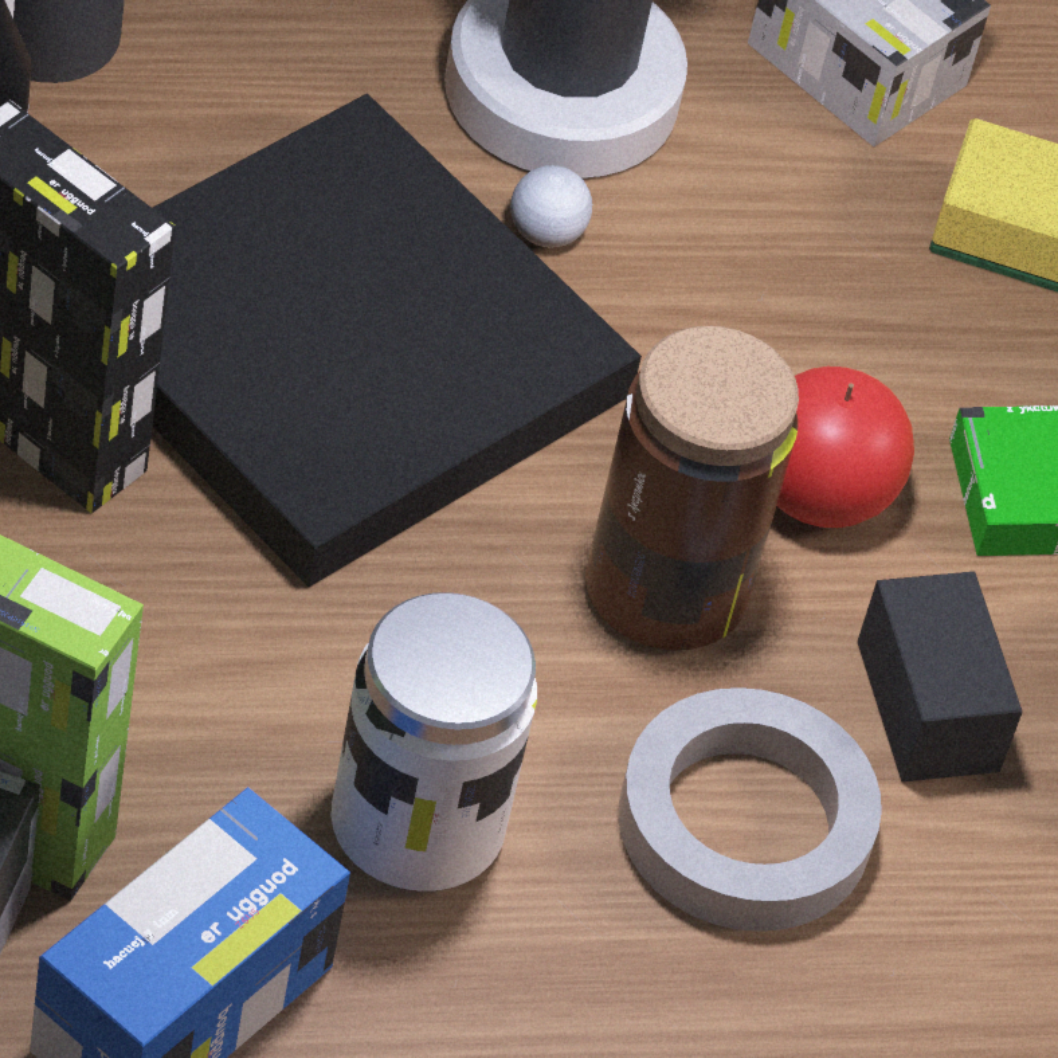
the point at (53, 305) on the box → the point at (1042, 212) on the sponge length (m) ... 0.52
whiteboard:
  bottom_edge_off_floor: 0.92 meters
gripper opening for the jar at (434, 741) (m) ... 0.08
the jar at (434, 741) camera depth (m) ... 1.94
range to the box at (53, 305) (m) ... 2.05
